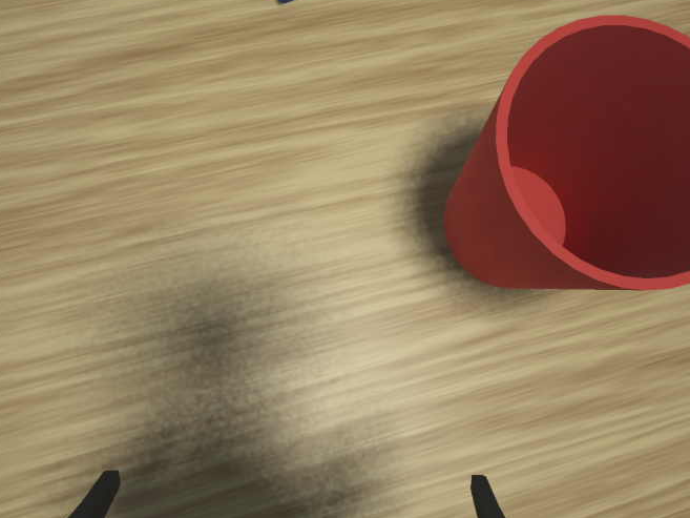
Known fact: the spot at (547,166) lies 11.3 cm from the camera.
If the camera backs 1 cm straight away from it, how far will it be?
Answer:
12.3 cm
